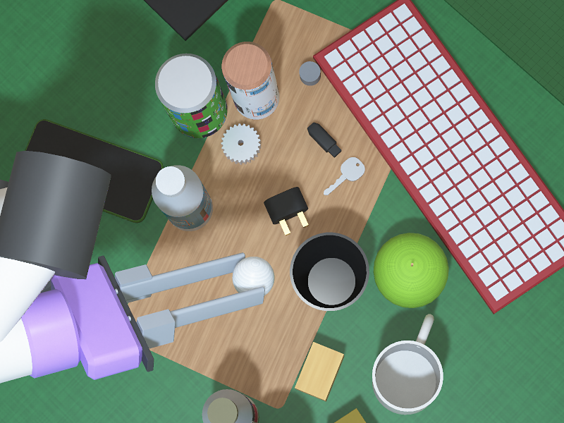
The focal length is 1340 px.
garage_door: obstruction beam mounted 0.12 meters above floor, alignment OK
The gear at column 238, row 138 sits 1.52 meters from the camera.
